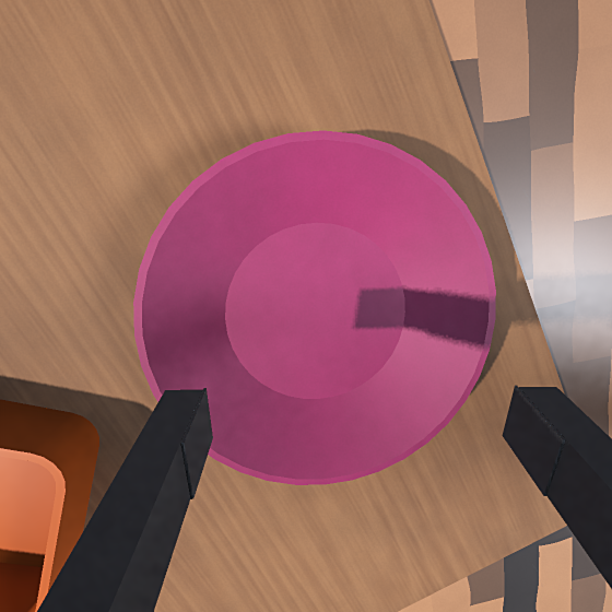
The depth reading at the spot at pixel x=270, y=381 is 17.2 cm.
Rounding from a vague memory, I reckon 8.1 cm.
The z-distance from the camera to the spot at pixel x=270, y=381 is 17.2 cm.
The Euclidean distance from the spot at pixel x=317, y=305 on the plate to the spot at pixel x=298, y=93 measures 8.8 cm.
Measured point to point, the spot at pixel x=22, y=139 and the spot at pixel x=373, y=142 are 13.4 cm apart.
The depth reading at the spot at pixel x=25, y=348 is 16.1 cm.
